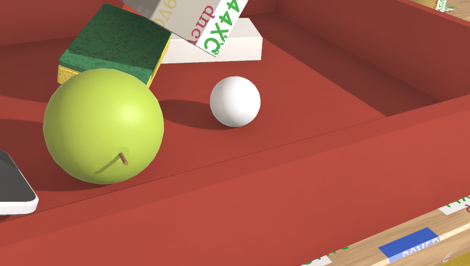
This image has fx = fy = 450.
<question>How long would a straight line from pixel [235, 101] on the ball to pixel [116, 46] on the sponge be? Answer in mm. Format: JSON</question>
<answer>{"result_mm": 119}</answer>
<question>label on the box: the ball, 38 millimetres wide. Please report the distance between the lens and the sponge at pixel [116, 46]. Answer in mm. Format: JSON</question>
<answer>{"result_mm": 380}</answer>
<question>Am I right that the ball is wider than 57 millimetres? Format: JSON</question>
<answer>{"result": false}</answer>
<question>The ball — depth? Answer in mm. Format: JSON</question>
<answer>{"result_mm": 337}</answer>
